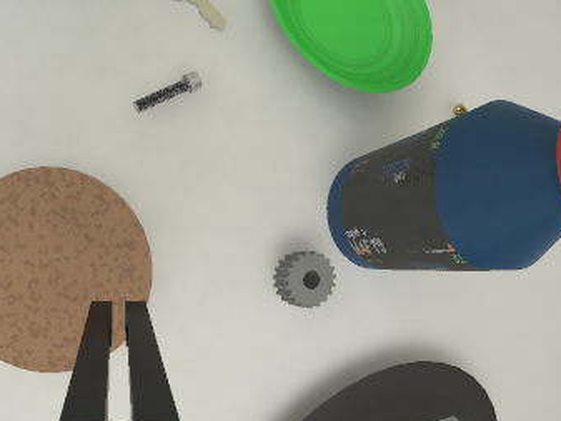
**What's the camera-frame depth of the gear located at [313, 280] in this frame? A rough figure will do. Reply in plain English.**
22cm.

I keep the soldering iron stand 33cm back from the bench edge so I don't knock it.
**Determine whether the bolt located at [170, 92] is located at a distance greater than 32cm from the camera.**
No.

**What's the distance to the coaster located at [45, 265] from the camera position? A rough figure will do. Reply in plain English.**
Around 18cm.

